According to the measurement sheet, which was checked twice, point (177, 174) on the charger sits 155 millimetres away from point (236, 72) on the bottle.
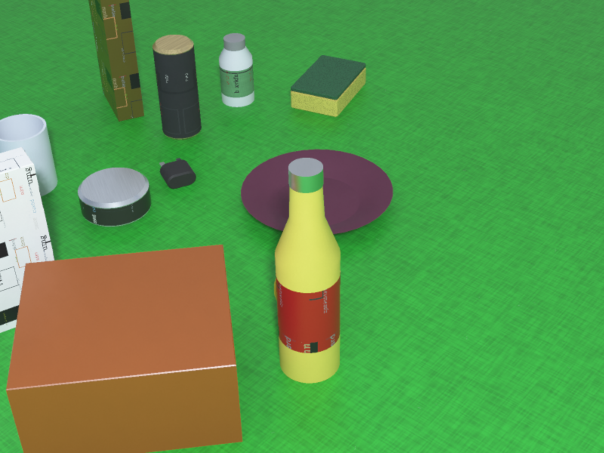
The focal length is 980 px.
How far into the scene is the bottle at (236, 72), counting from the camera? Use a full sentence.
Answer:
The depth at the bottle at (236, 72) is 977 millimetres.
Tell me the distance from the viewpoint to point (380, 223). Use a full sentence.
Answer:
The camera sees point (380, 223) at a depth of 833 millimetres.
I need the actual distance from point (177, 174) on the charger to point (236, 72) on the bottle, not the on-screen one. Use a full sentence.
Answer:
A string stretched from point (177, 174) on the charger to point (236, 72) on the bottle would measure 155 millimetres.
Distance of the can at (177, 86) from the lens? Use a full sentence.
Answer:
The depth of the can at (177, 86) is 912 millimetres.
